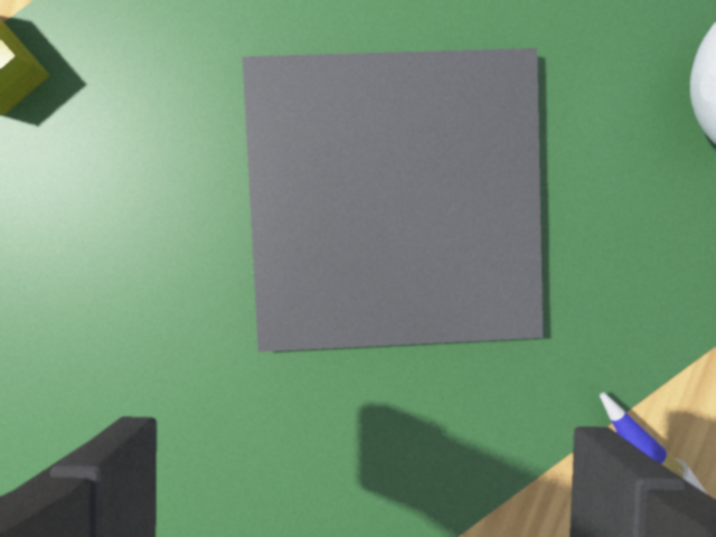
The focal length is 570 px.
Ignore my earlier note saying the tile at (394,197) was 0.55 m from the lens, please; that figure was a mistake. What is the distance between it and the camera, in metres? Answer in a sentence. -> The z-distance from the camera to the tile at (394,197) is 0.176 m.
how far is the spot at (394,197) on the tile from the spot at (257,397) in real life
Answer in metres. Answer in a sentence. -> The segment joining the spot at (394,197) on the tile and the spot at (257,397) has a length of 0.077 m.
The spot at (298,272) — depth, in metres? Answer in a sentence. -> The camera sees the spot at (298,272) at a depth of 0.176 m.
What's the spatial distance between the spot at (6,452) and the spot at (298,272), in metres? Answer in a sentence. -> Measured in 3D, the distance from the spot at (6,452) to the spot at (298,272) is 0.11 m.
